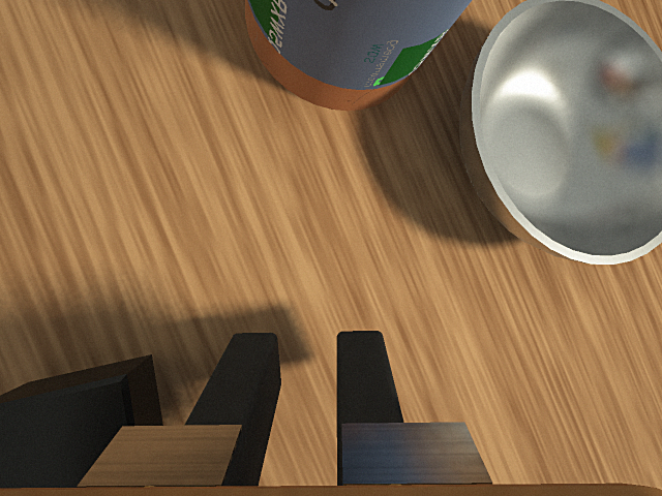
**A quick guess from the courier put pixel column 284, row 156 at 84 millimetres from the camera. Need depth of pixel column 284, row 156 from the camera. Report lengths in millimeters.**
Approx. 122 millimetres

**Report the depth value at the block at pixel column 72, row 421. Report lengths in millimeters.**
Approx. 79 millimetres

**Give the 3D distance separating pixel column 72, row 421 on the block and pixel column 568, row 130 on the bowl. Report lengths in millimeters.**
Approx. 203 millimetres

